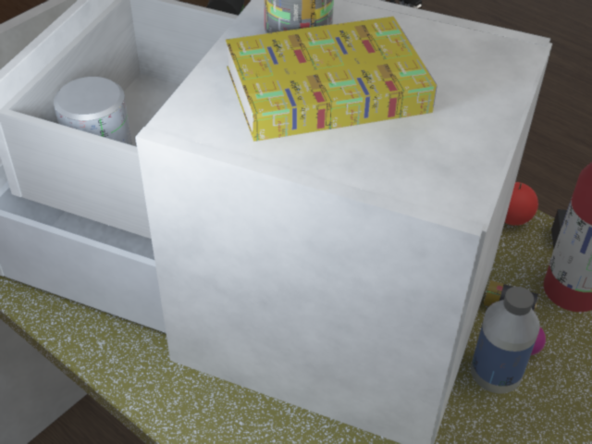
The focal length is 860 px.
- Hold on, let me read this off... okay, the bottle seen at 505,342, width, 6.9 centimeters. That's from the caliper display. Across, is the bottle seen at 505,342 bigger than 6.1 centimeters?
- Yes.
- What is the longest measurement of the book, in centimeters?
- 21.2 centimeters.
